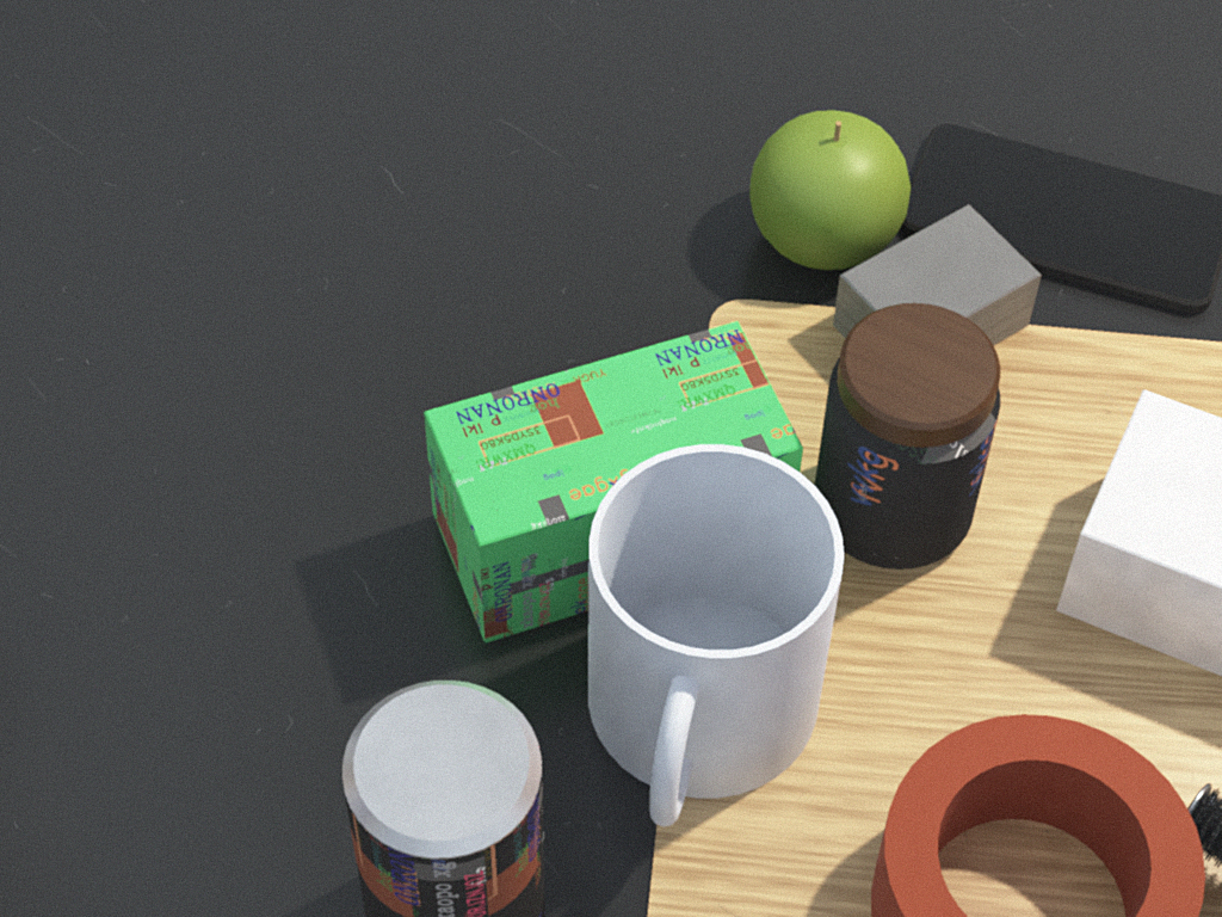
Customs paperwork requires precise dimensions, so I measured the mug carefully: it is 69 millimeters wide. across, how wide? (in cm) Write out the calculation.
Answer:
True span ≈ 6.9 cm (your figure)
Answer: 6.9 cm
